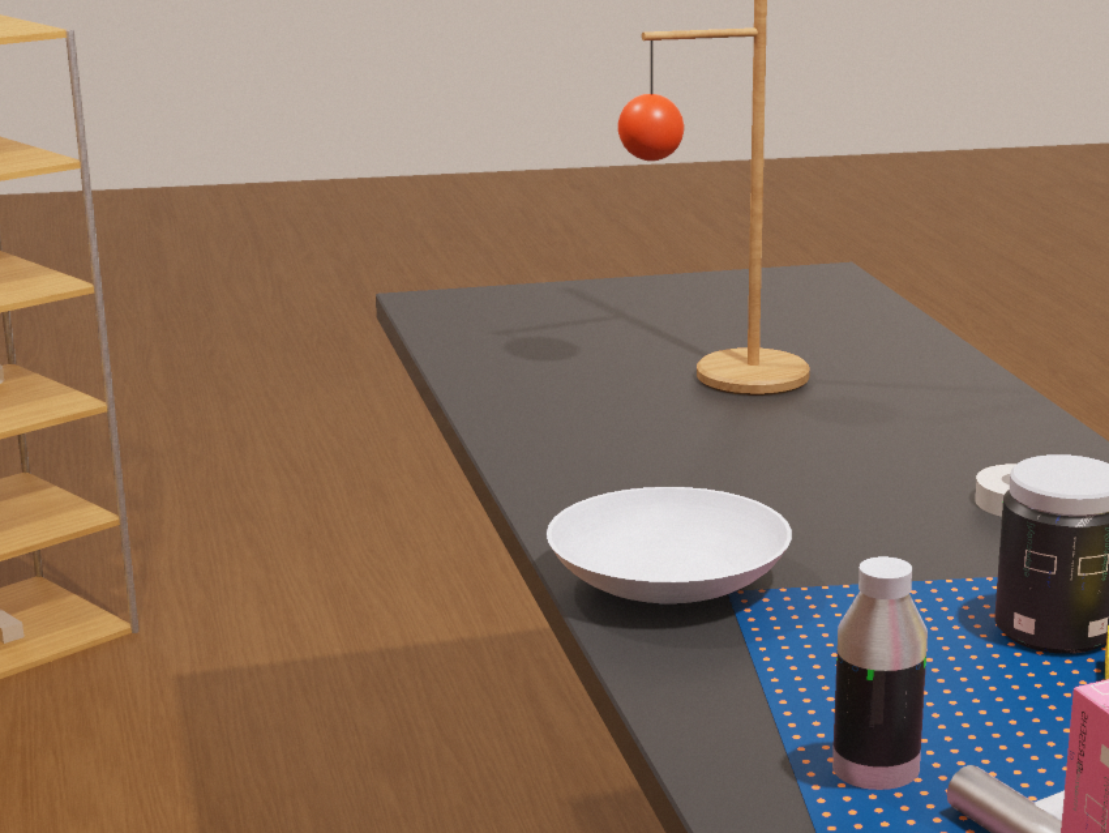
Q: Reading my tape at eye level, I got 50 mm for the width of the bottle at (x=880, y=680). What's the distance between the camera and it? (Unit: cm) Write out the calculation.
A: Actual size ≈ 5.0 cm (as stated)
Endpoints: (837, 671), (924, 675)
Apparent size = √((924 − 837)² + (675 − 671)²) = 87 px
Focal length ≈ 1970 px
Depth = focal length × actual size ÷ apparent size = 1970 × 5.0 ÷ 87 = 113.2 cm
